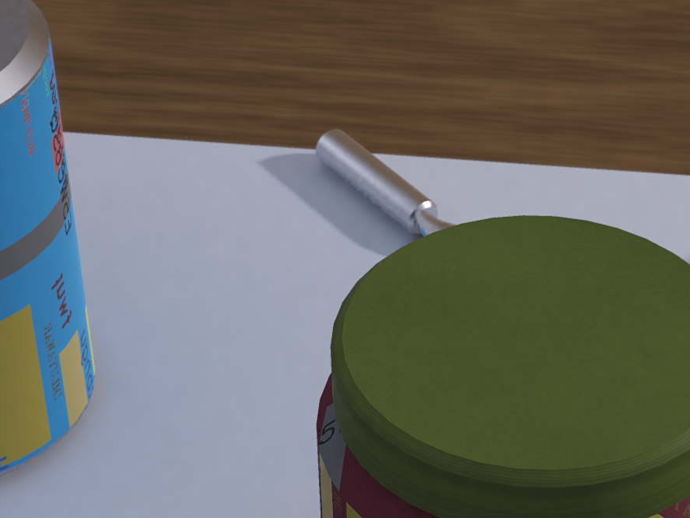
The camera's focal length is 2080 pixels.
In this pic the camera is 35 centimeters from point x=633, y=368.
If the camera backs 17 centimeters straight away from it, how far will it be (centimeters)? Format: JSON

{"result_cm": 52}

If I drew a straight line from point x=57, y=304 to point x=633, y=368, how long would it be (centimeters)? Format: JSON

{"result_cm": 19.3}

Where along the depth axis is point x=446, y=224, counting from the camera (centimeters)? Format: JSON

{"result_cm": 58.3}

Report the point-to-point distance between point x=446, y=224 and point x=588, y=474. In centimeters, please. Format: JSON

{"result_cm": 25.5}

